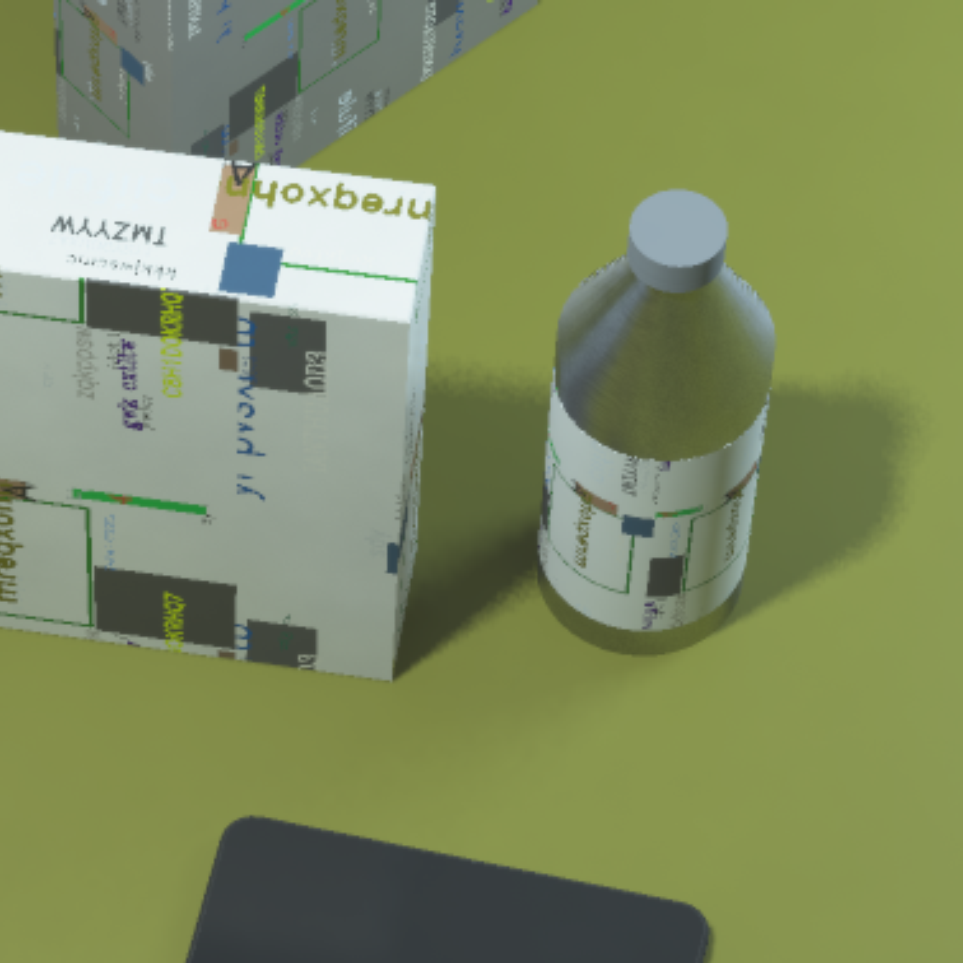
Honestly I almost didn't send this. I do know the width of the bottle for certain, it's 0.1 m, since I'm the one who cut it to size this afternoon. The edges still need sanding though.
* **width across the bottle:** 0.1 m
